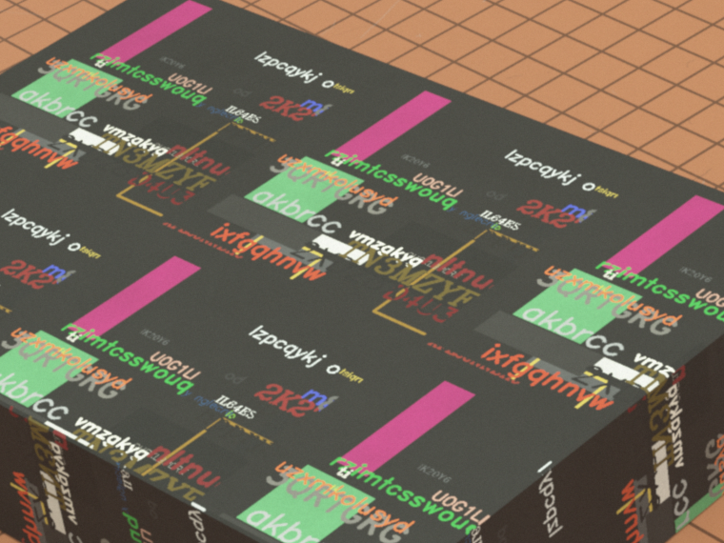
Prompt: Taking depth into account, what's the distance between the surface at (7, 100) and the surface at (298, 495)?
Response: 23.5 cm or so.

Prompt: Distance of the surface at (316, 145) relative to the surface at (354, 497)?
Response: I get 17.2 cm.

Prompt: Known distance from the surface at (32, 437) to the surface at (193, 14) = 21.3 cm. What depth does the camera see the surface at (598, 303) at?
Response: That's 85.1 cm.

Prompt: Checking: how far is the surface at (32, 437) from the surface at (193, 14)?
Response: It's 21.3 cm, as stated.

